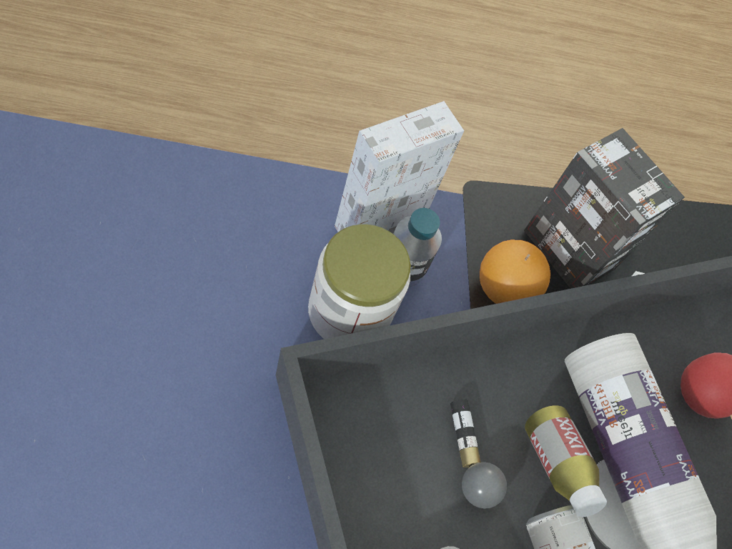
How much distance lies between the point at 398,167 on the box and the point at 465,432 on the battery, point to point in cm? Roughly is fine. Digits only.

27

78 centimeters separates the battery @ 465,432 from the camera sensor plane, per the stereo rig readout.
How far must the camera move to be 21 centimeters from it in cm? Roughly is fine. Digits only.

57

